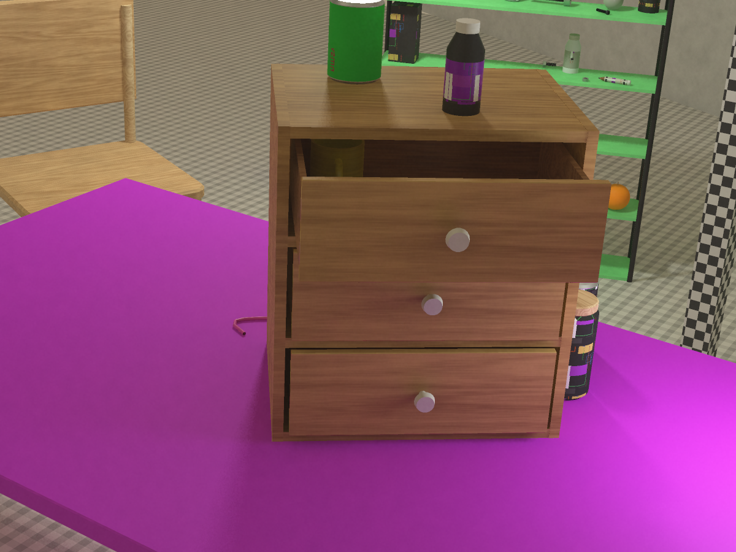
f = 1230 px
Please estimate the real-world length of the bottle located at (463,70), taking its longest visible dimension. About 0.12 m.
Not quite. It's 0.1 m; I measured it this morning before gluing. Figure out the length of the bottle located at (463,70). 0.1 m.
